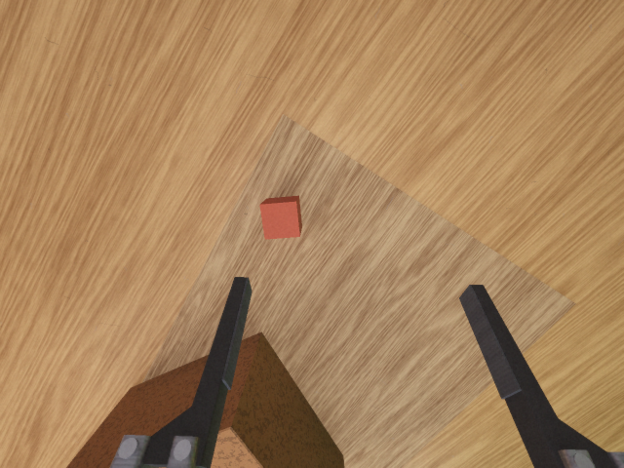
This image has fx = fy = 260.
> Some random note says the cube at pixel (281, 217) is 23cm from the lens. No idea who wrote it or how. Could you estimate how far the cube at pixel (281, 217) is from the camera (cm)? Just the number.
18.5
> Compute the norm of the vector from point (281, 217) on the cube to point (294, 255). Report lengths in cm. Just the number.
4.7
